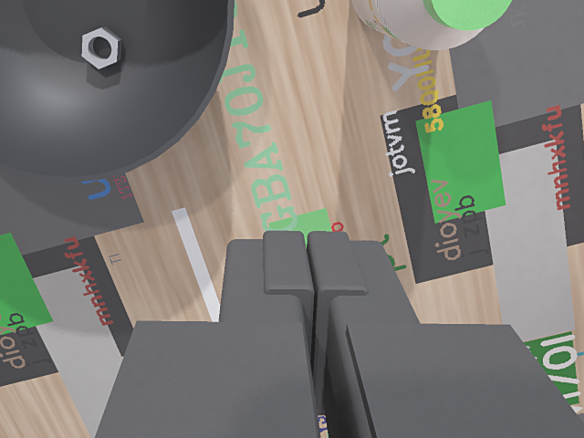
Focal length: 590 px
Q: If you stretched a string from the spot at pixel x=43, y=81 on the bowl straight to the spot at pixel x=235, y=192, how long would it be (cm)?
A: 13 cm.
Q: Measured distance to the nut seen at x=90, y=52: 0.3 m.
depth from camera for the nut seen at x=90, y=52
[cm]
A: 30 cm.
